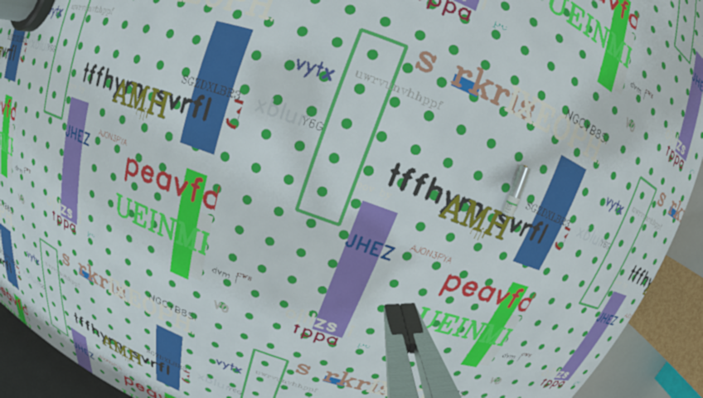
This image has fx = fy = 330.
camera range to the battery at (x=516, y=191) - 25.4 cm
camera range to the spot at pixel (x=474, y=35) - 23 cm
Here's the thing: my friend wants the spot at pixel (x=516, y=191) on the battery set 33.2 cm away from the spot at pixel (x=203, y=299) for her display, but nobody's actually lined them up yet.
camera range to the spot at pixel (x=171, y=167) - 26.3 cm
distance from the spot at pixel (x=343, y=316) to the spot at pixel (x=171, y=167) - 21 cm
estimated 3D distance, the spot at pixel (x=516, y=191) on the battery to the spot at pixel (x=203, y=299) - 31.1 cm
